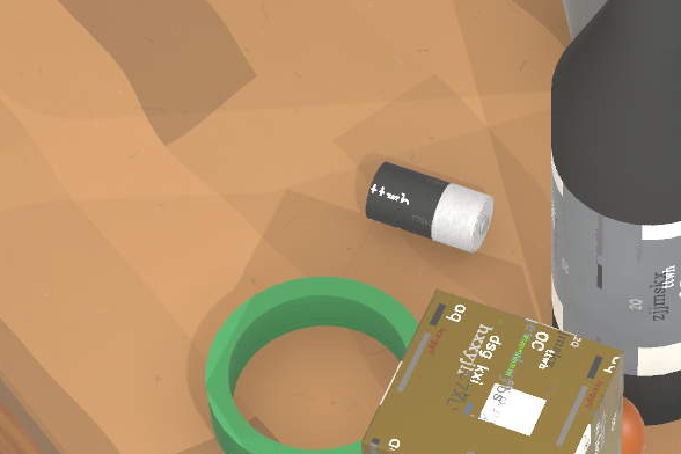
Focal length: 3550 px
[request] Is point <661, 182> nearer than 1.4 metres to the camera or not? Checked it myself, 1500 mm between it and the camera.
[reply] nope
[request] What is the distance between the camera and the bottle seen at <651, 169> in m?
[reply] around 1.49 metres
